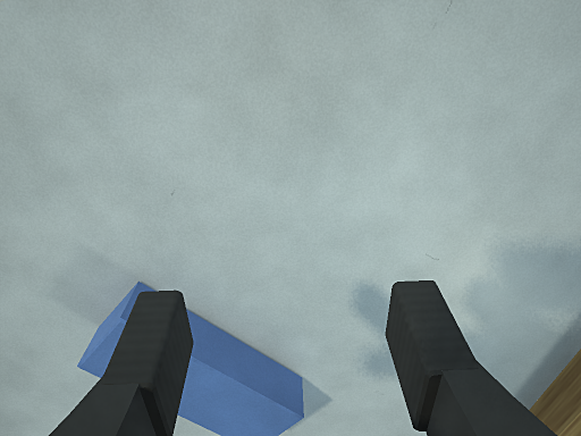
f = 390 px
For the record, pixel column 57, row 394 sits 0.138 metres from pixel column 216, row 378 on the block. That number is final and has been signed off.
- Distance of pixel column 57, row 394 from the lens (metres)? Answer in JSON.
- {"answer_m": 0.279}
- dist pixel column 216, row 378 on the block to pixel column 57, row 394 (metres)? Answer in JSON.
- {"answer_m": 0.138}
